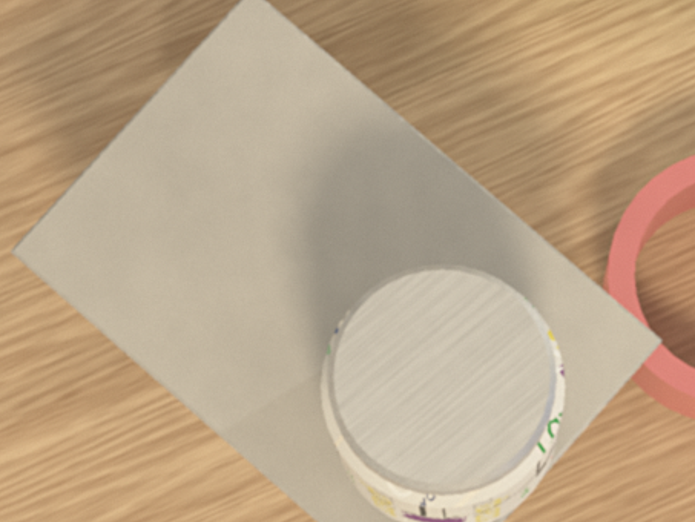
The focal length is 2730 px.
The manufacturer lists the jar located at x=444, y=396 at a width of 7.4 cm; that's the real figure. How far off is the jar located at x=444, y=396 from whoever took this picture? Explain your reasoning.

Actual size = 7.4 cm (your figure)
Endpoints: (334, 444), (557, 349)
Size in pixels = √((557 − 334)² + (444 − 349)²) = 242 px
Distance from the camera = focal length × actual size ÷ size in pixels = 2730 × 7.4 ÷ 242 = 83.5 cm
